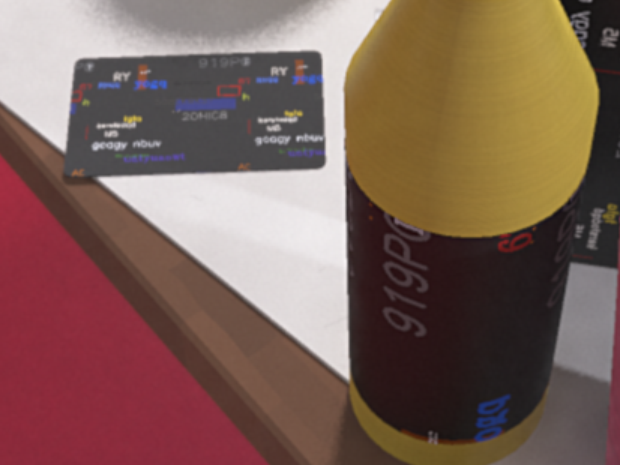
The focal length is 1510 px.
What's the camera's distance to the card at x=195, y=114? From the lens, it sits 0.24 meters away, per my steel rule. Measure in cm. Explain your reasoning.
Depth ≈ 24.0 cm (from the question)
So the depth is 24.0 cm.
